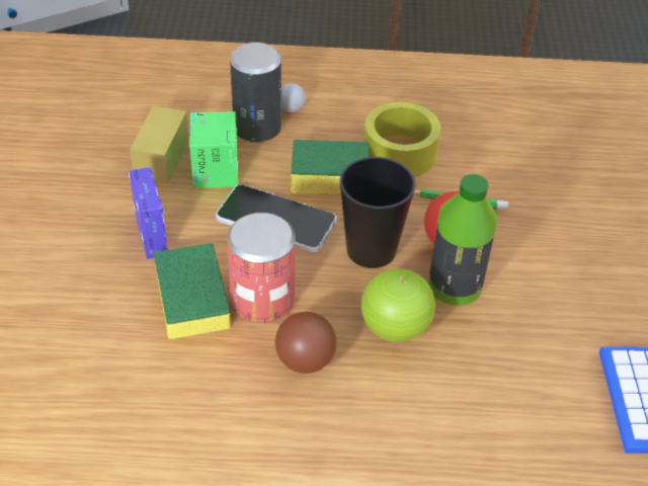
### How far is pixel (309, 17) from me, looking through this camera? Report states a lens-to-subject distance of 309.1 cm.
309.1 cm

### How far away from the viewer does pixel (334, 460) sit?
102.1 cm

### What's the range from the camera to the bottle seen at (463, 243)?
109.4 cm

